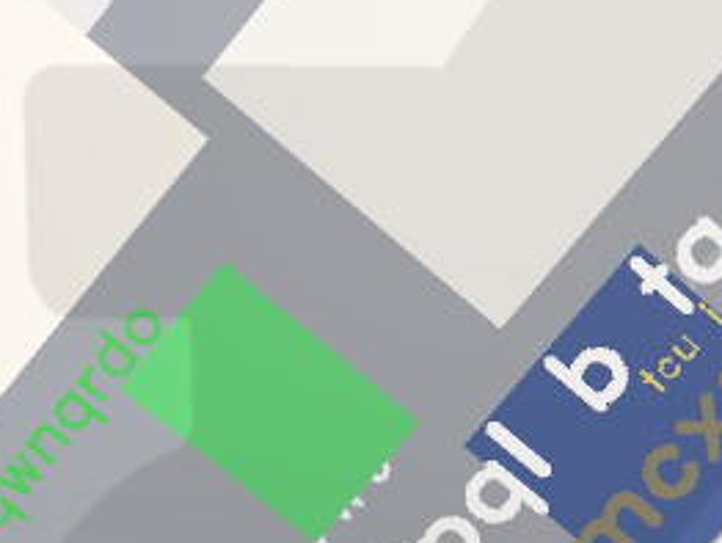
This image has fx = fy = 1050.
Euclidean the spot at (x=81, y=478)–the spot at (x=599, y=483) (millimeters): 78
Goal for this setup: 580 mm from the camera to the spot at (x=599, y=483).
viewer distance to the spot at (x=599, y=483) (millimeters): 160
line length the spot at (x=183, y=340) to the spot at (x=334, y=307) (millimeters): 23
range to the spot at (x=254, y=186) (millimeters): 151
